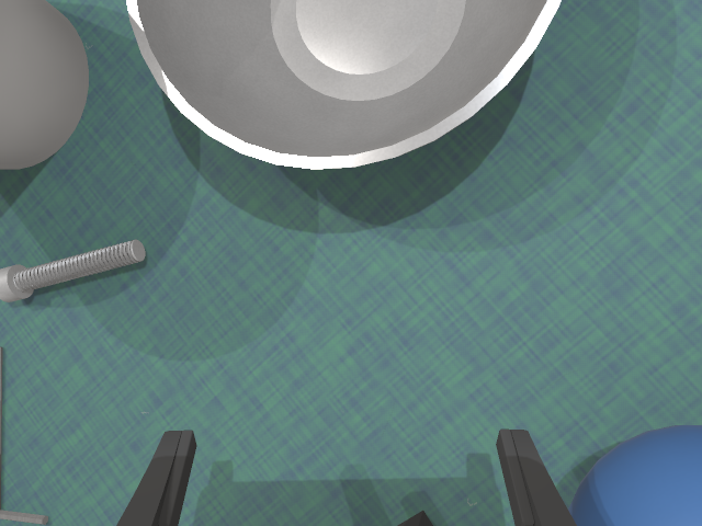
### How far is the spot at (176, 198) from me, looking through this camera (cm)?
20.5

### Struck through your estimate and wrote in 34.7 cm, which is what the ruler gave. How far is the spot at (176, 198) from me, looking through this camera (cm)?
34.7

